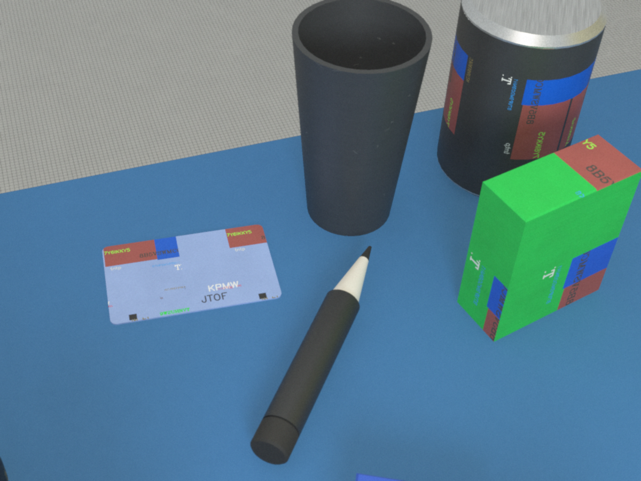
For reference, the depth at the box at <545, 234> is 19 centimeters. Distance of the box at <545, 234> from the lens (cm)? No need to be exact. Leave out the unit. 19
